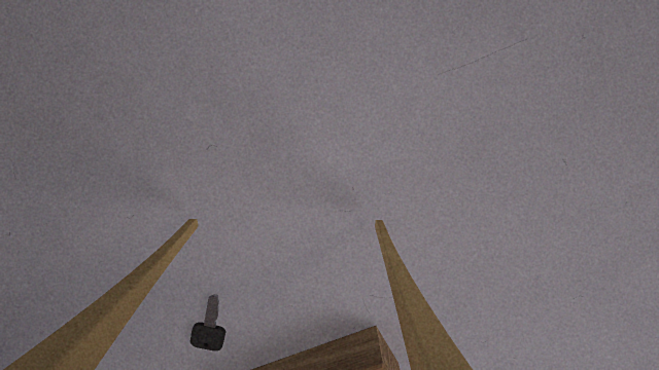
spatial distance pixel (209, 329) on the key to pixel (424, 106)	20.5 cm.
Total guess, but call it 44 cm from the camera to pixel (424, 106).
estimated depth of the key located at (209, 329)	20.6 cm.
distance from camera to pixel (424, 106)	14.8 cm.
